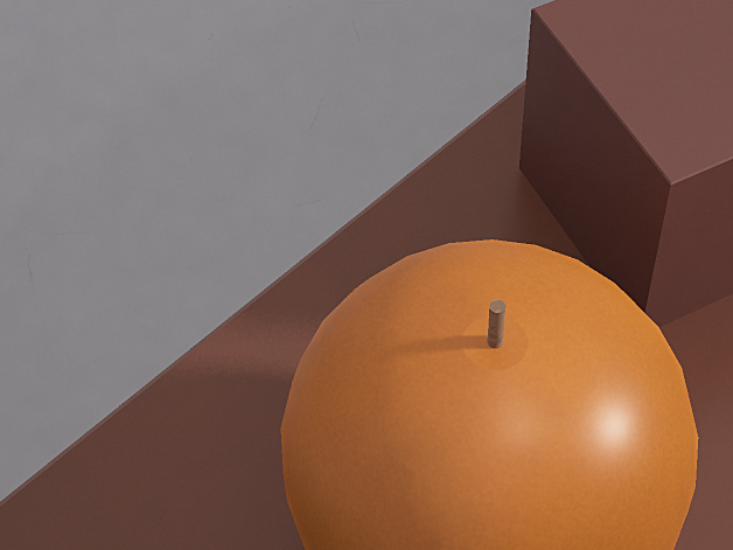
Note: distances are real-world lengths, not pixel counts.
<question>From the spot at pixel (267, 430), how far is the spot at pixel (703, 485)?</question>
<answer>about 8.8 centimetres</answer>
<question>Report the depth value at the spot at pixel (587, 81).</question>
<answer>about 30.3 centimetres</answer>
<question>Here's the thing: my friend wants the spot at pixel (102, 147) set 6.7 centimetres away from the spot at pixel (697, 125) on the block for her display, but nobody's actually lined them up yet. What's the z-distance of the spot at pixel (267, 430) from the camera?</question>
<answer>about 31.9 centimetres</answer>
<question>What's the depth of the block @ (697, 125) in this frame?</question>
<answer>about 29.5 centimetres</answer>
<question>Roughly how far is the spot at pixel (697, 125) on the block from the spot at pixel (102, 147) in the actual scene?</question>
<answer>about 105.5 centimetres</answer>
